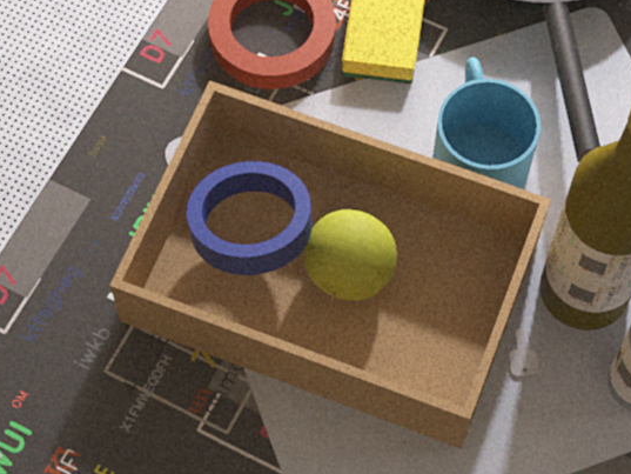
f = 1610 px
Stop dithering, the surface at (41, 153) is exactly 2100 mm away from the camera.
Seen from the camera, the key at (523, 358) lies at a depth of 1306 mm.
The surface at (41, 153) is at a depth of 2100 mm.
